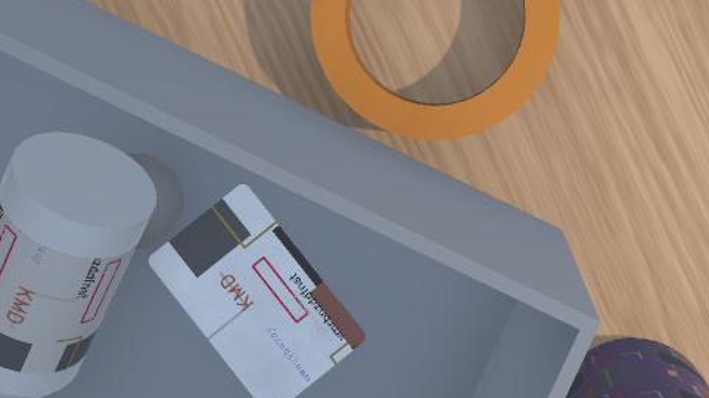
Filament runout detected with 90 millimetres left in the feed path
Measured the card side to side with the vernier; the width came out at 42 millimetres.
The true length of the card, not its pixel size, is 68 millimetres.
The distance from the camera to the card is 525 millimetres.
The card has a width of 42 millimetres.
